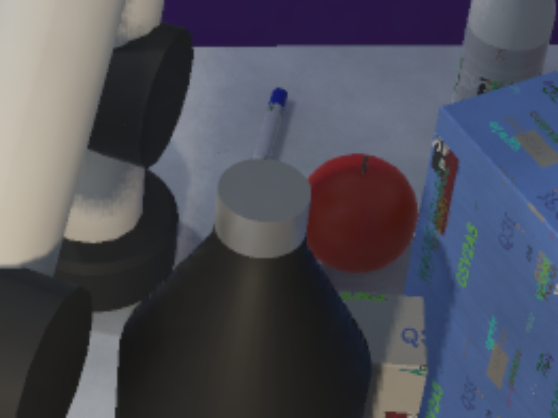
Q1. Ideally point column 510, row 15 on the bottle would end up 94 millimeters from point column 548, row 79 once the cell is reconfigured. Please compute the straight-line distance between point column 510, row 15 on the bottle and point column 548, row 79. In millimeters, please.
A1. Straight line: 241 millimeters.

